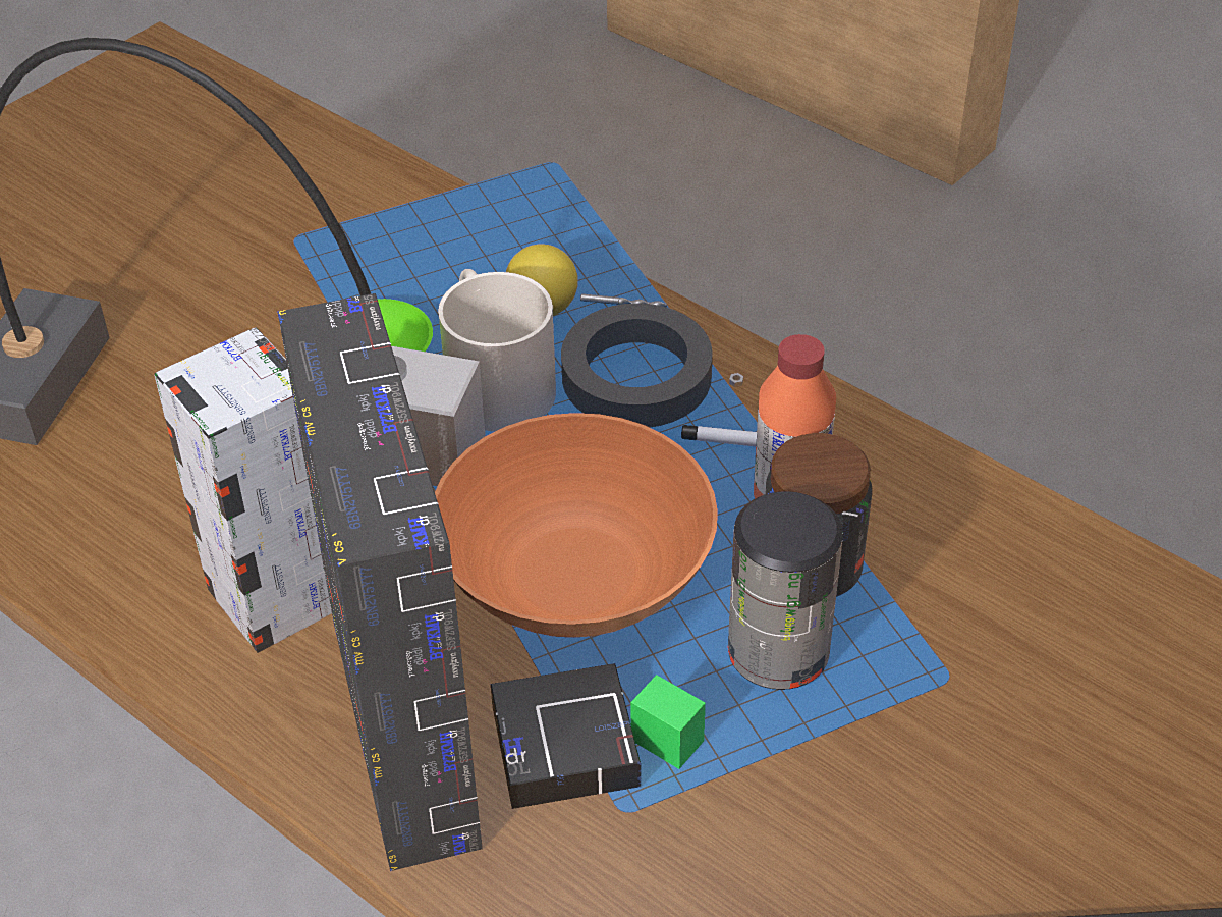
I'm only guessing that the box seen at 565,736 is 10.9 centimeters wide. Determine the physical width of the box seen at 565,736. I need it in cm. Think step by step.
Depth ≈ 114.8 cm
Endpoints: (500, 746), (629, 724)
Span in the image = √((629 − 500)² + (746 − 724)²) = 131 px
Focal length ≈ 1880 px
Actual span = depth × span in the image / focal length = 114.8 × 131 / 1880 = 8.0 cm
